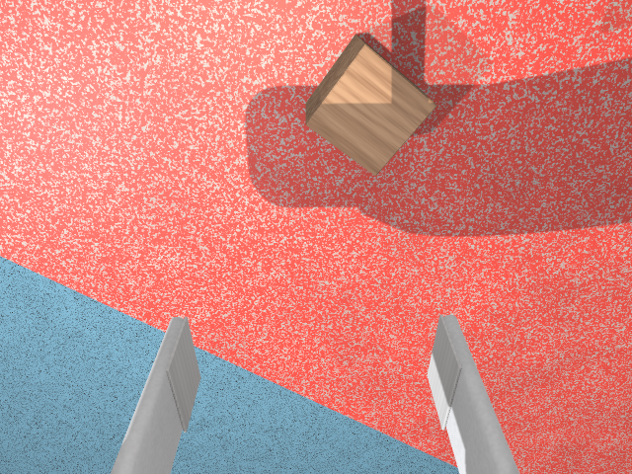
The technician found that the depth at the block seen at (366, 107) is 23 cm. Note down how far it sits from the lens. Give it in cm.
23 cm
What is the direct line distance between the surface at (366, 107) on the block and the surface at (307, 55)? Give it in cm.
6.3 cm
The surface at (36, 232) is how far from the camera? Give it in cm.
32.4 cm
